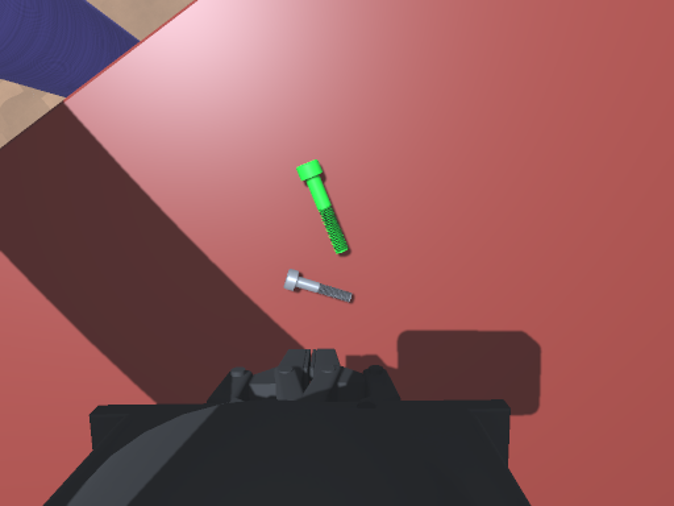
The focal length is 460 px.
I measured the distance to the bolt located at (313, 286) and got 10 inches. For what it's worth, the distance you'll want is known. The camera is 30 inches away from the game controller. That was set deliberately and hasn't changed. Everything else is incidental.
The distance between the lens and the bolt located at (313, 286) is 10 inches.
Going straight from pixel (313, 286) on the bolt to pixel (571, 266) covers 6 inches.
